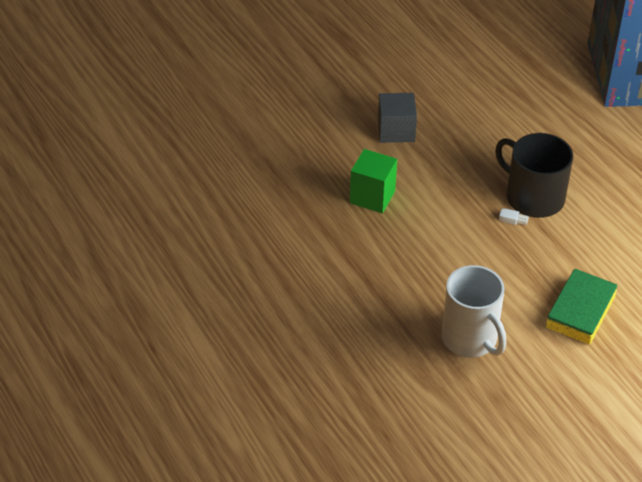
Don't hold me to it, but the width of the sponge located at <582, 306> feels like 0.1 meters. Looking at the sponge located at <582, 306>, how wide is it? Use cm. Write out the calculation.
Depth ≈ 204.2 cm
Edges: (559, 295), (603, 317)
Size in pixels = sqrt((603 - 559)^2 + (317 - 295)^2) = 49 px
Focal length ≈ 1490 px
Actual size = depth * size in pixels / focal length = 204.2 * 49 / 1490 = 6.7 cm
